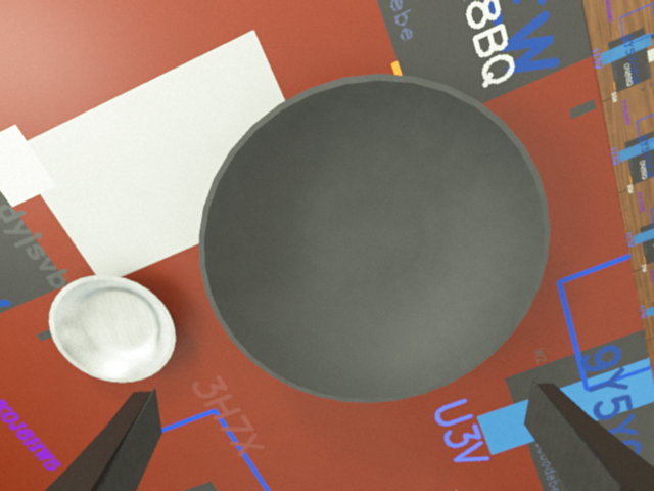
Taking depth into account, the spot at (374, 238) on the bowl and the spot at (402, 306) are 52 mm apart.
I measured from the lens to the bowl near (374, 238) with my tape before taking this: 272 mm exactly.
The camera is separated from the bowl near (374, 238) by 272 mm.
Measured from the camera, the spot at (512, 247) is 247 mm away.
